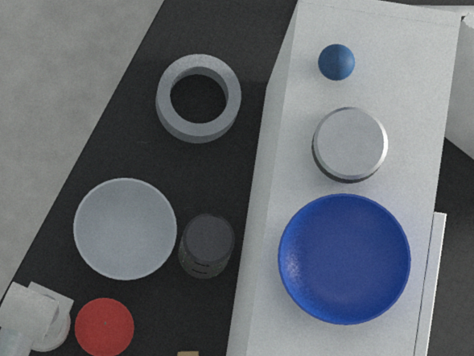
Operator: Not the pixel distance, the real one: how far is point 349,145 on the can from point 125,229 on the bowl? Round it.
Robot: Roughly 60 cm.
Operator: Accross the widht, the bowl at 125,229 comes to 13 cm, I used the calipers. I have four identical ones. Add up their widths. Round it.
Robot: That comes to 52 cm.
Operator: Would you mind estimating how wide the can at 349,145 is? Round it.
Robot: 8 cm
